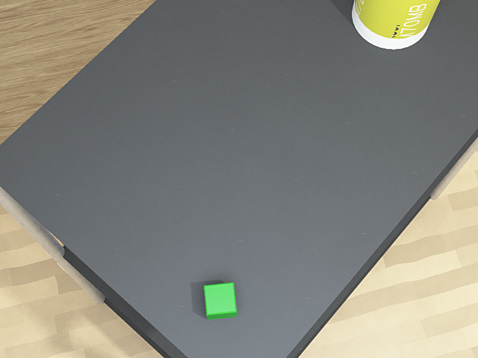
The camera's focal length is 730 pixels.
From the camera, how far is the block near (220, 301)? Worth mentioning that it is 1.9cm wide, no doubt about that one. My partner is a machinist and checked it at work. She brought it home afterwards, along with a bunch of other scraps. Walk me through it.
Real size = 1.9 cm, as given
Edges: (205, 302), (235, 299)
Size in pixels = sqrt((235 - 205)^2 + (302 - 299)^2) = 30 px
Distance from the camera = focal length * real size / size in pixels = 730 * 1.9 / 30 = 46.2 cm
